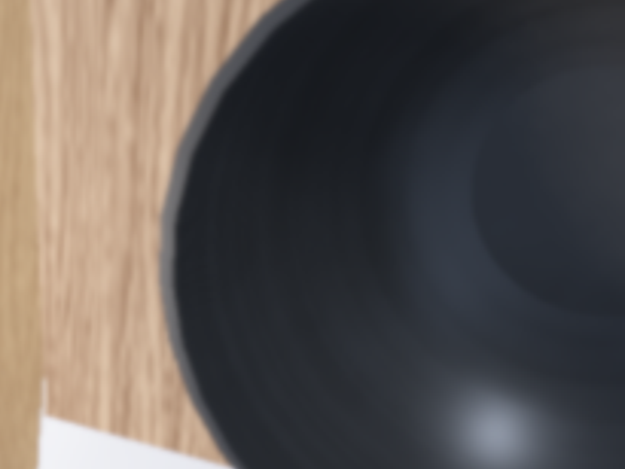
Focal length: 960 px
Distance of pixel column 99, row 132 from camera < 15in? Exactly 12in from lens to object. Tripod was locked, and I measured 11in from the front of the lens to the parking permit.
yes
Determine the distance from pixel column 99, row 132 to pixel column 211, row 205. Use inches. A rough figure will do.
4
